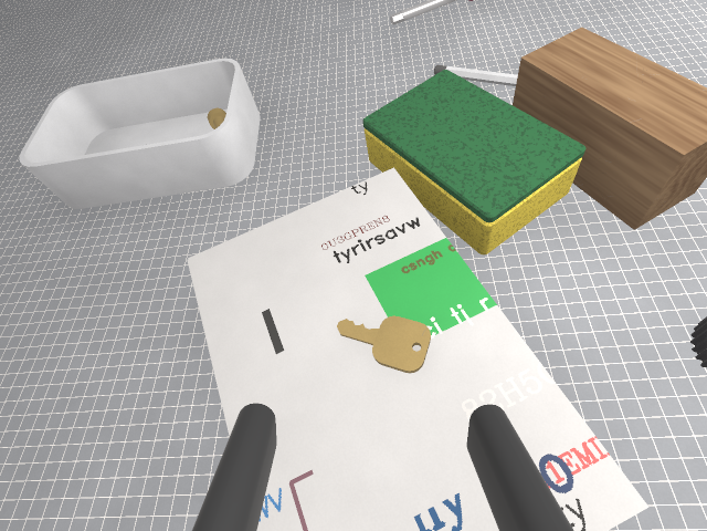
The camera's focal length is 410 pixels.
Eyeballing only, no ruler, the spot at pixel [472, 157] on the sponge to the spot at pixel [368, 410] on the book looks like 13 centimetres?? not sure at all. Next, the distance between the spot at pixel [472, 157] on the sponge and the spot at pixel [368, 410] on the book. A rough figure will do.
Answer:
15 centimetres
